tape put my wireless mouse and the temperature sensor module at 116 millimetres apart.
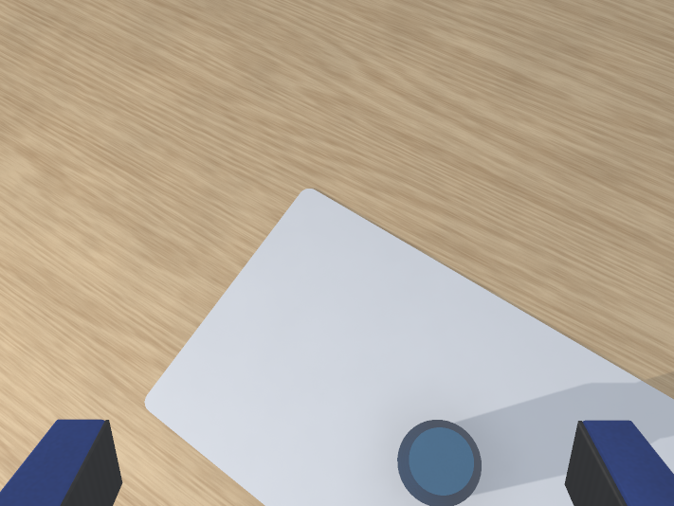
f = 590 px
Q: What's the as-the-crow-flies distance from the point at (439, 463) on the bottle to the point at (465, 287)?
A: 164 millimetres.
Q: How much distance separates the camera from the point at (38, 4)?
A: 572 millimetres.
